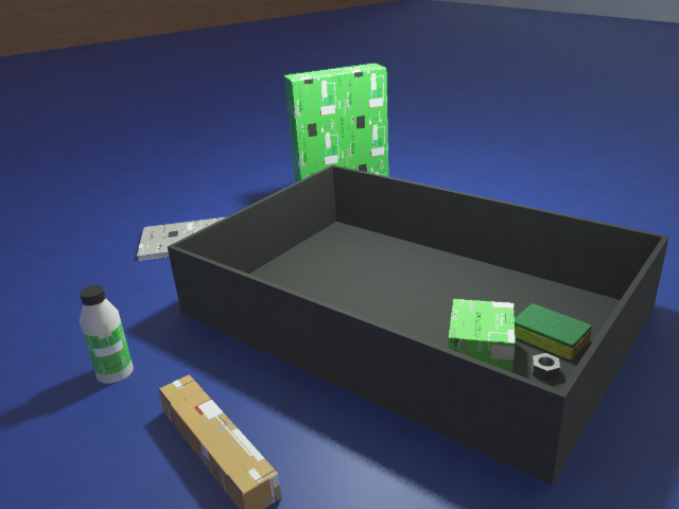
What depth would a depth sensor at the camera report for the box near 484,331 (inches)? 31.2
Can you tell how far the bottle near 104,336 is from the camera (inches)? 31.9
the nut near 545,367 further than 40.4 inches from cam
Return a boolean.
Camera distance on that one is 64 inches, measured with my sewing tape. true
